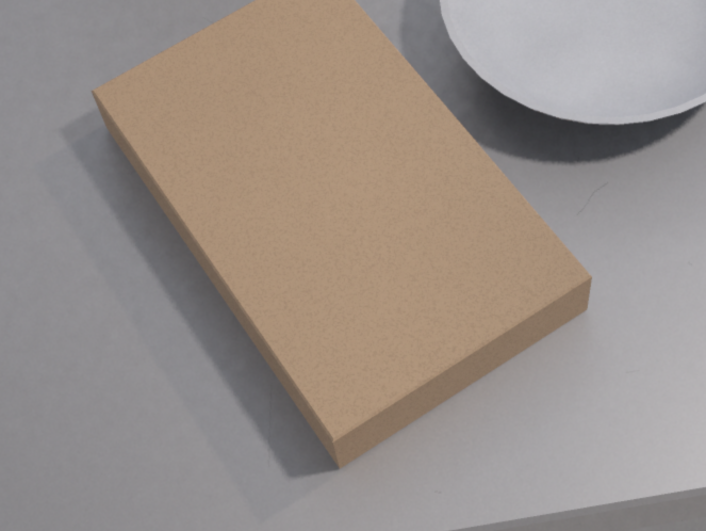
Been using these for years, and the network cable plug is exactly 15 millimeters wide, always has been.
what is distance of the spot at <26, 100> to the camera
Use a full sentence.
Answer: The z-distance from the camera to the spot at <26, 100> is 567 millimeters.
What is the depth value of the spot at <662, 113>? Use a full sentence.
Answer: The distance from the camera to the spot at <662, 113> is 507 millimeters.
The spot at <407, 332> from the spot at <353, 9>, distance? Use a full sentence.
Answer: The straight-line distance between the spot at <407, 332> and the spot at <353, 9> is 143 millimeters.
